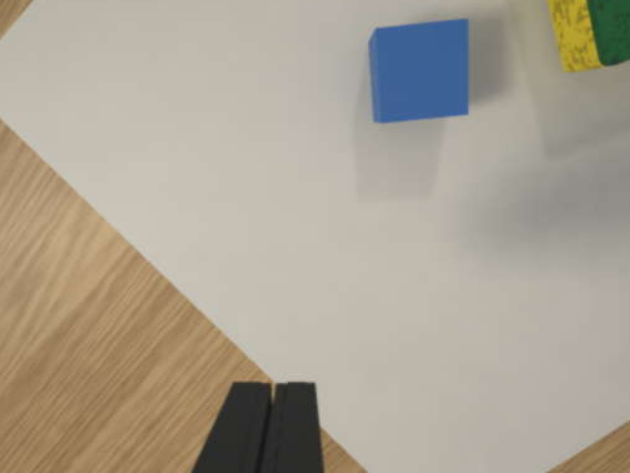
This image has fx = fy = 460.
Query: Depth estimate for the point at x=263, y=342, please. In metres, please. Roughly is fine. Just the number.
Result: 0.21
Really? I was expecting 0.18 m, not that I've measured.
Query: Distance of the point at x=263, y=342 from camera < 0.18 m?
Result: nope
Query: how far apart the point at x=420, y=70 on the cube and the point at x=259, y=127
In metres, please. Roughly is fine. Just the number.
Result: 0.07
